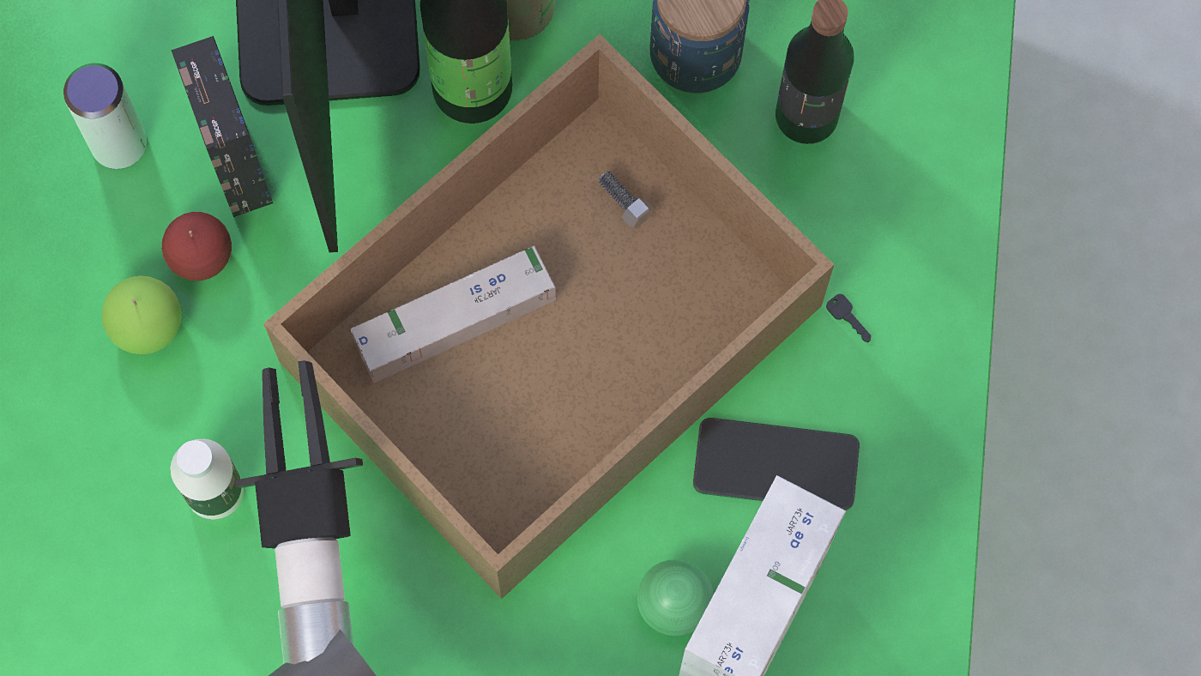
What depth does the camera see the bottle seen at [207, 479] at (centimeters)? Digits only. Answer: 213
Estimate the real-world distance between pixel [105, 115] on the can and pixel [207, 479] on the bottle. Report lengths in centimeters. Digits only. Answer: 34
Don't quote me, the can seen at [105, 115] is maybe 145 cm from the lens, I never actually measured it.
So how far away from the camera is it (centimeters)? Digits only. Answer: 220
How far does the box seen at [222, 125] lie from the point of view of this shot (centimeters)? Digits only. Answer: 215
